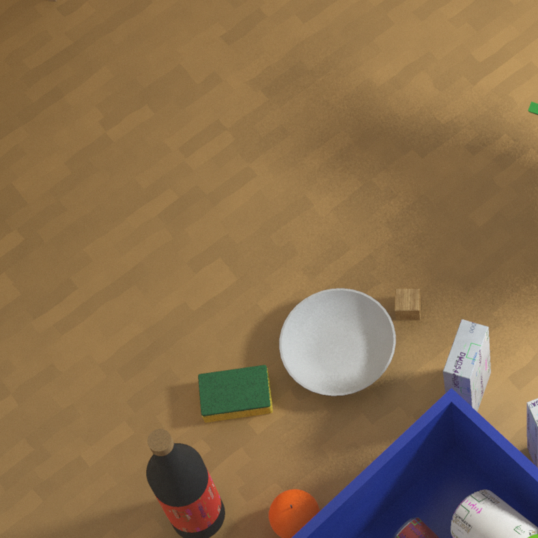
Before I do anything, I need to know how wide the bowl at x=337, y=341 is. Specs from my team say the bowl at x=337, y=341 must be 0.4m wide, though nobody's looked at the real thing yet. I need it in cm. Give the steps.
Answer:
Distance from the camera: about 270.3 cm
Edge pixels: (280, 341), (394, 341)
Apparent size = 394 - 280 = 114 px
Focal length: about 1890 px
Real size = distance from the camera * apparent size / focal length = 270.3 * 114 / 1890 = 16.3 cm
